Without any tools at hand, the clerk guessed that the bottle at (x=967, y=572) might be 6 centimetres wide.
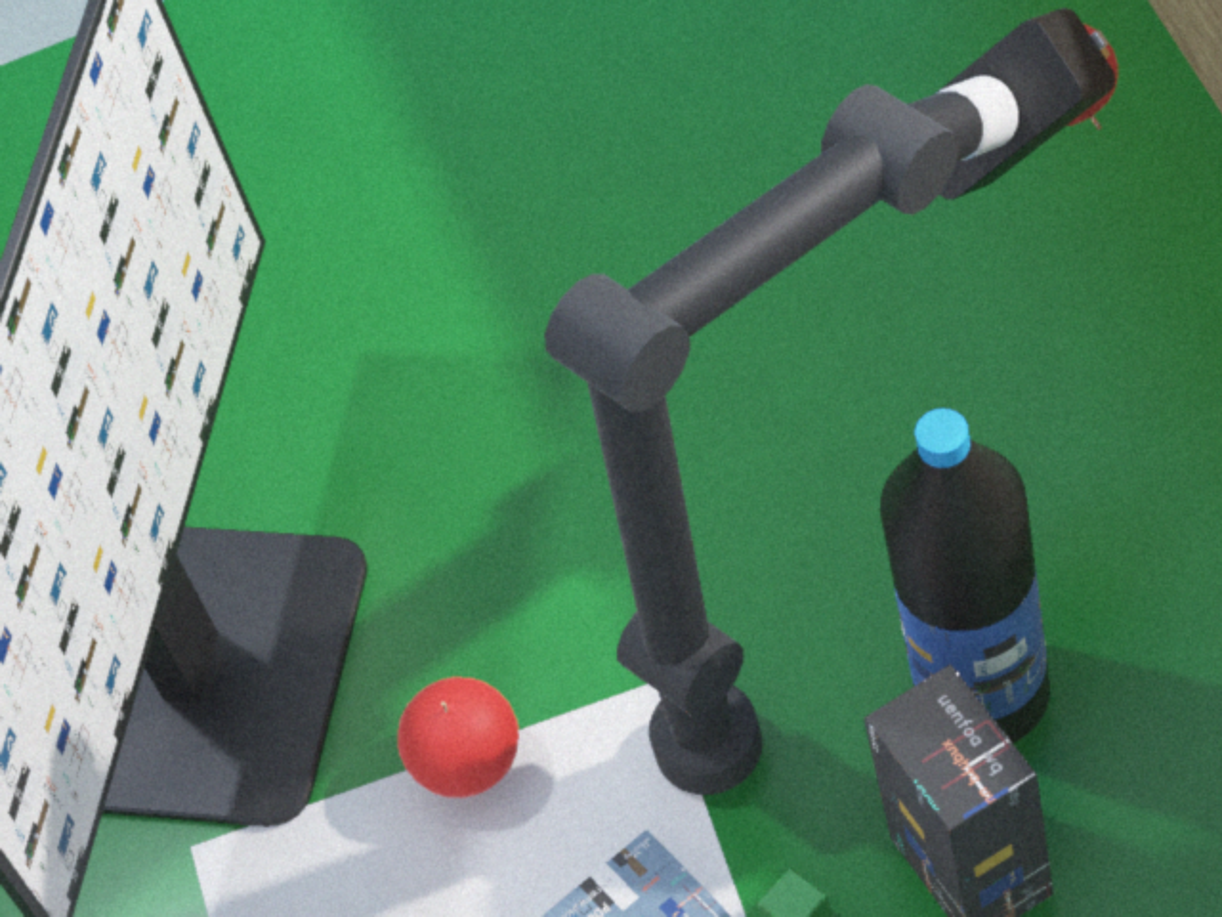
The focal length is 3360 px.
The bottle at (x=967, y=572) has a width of 9 centimetres.
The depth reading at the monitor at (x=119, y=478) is 206 centimetres.
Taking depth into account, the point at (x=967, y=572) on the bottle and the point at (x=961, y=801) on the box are 13 centimetres apart.
